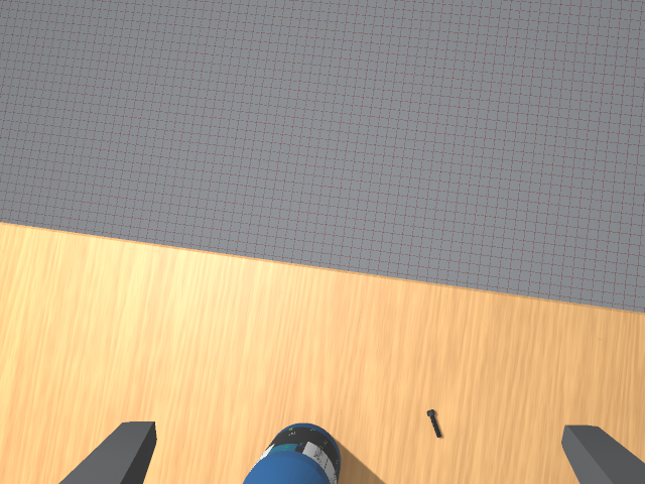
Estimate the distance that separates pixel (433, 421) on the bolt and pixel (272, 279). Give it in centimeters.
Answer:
Estimated: 17.1 centimetres.
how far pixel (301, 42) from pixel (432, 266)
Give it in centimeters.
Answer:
I get 68.9 centimetres.
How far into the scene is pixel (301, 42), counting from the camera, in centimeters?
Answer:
The depth is 146.2 centimetres.
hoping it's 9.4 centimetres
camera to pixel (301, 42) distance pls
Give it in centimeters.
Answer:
About 146.2 centimetres from the camera.
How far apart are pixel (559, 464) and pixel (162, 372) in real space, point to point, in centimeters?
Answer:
Around 32.3 centimetres.
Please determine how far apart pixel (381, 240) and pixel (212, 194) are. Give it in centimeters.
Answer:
Looks like 46.3 centimetres.
